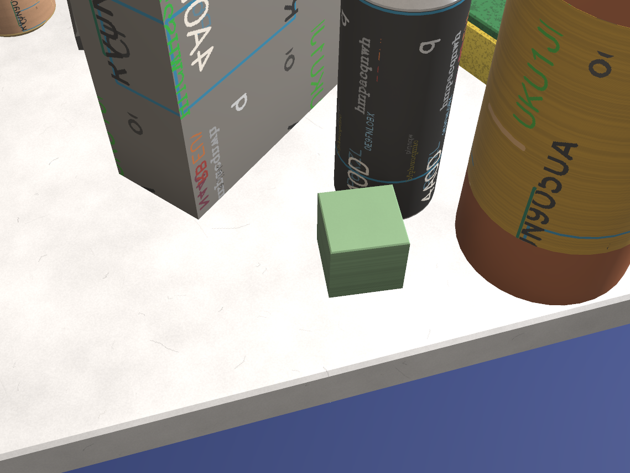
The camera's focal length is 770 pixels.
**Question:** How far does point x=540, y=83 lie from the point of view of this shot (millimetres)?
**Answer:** 277 mm

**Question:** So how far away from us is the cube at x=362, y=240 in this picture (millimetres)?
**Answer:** 340 mm

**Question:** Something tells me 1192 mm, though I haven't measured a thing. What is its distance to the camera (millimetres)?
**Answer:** 340 mm

